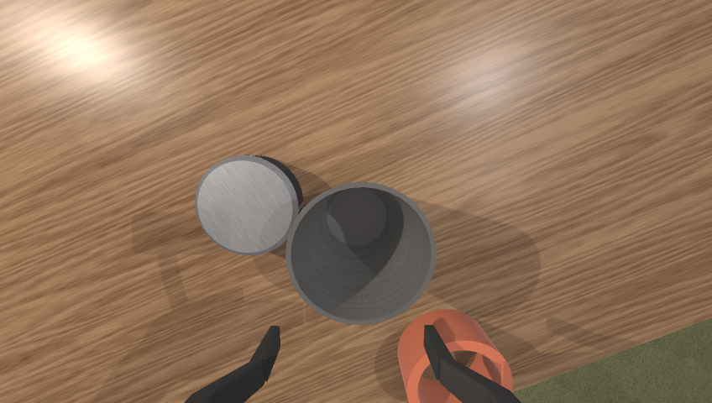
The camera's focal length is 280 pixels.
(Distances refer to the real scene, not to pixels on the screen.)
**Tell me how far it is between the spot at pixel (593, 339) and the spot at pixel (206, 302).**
408 mm

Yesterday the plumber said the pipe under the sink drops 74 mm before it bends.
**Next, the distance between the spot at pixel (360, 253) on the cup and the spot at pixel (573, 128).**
228 mm

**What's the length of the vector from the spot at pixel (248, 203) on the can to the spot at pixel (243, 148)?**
59 mm

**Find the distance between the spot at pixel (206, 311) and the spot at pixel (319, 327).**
115 mm

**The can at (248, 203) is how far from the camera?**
225 mm

